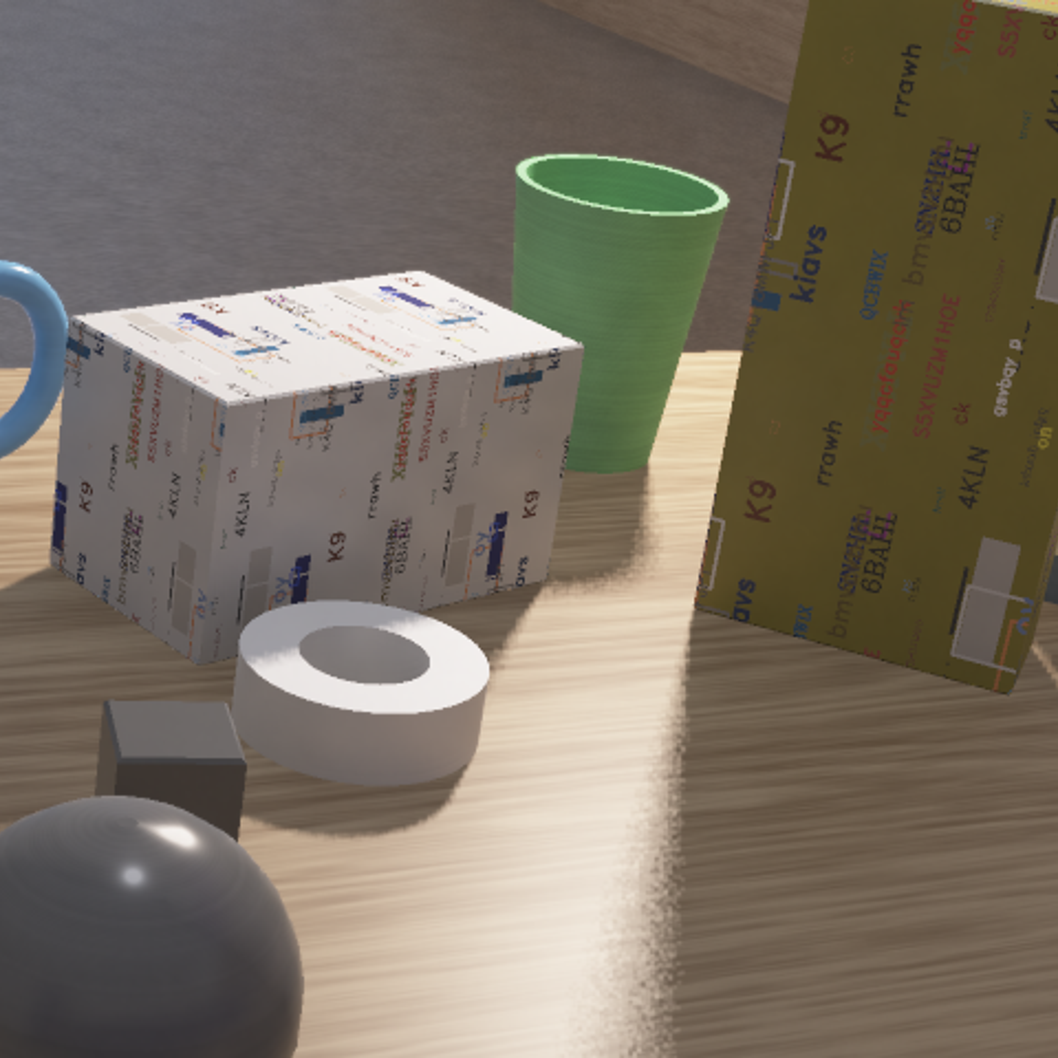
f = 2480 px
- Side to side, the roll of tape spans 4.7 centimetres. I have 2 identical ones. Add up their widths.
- 9.4 centimetres
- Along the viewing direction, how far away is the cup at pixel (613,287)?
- 60.8 centimetres
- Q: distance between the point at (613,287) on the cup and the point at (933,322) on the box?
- 10.8 centimetres
